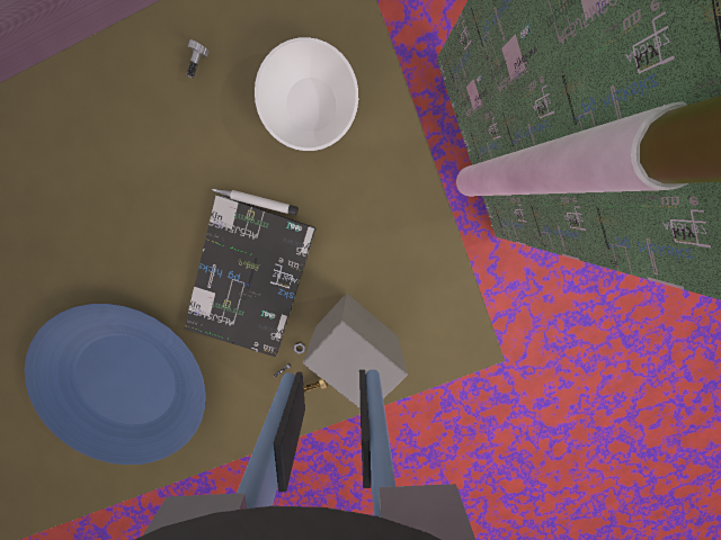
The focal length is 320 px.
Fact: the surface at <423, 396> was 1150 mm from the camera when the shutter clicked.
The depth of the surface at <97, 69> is 349 mm.
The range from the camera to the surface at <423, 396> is 1150 mm.
